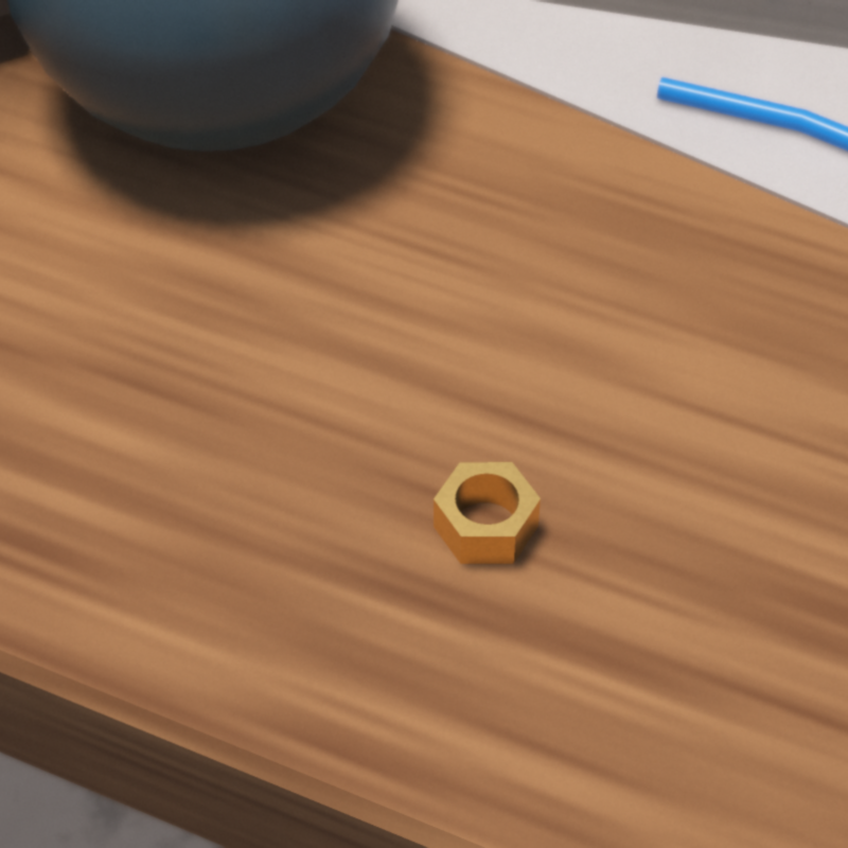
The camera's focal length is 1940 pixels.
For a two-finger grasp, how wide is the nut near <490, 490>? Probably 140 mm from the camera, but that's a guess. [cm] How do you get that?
Distance ≈ 26.8 cm
Edge pixels: (434, 513), (539, 513)
Size in pixels = 539 − 434 = 105 px
Actual size = distance × size in pixels / focal length = 26.8 × 105 / 1940 = 1.5 cm
